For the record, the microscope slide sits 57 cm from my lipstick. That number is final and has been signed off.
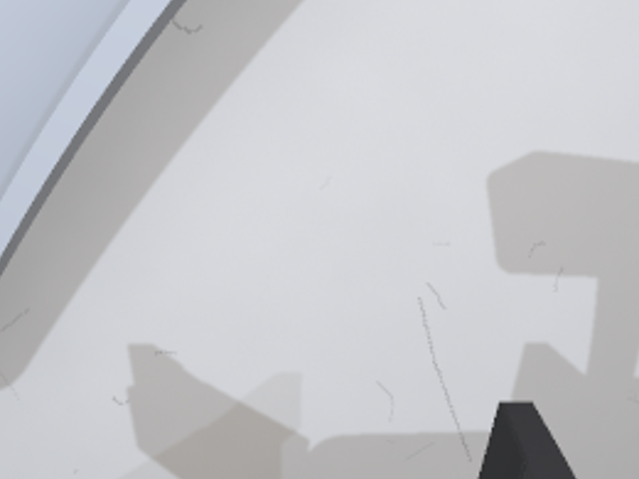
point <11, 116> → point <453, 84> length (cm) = 9.8
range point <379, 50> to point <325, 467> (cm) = 12.1
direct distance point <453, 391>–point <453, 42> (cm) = 9.5
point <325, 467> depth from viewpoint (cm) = 18.4
